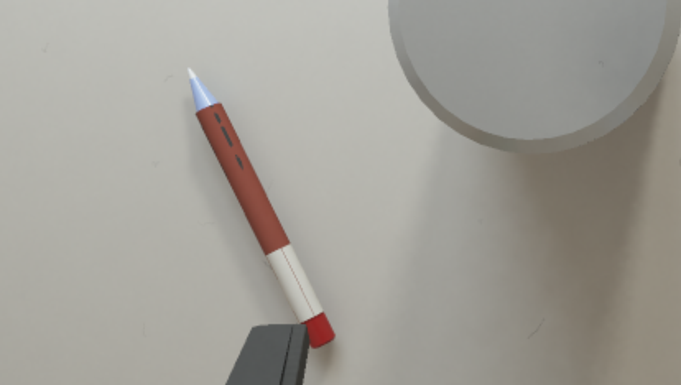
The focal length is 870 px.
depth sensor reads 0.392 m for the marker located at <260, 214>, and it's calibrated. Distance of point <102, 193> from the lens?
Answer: ~0.431 m.
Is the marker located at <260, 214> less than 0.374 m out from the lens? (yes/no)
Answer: No.
